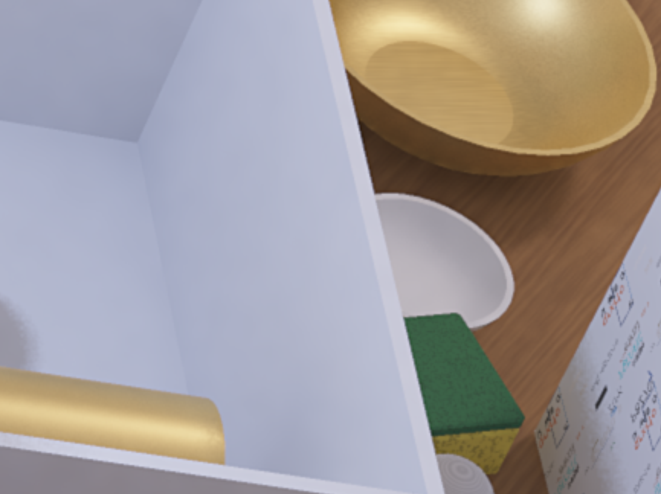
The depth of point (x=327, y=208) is 2.7 metres.
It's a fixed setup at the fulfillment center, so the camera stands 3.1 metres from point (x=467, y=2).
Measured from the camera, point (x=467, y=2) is 3.1 metres away.
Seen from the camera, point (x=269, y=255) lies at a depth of 2.8 metres.
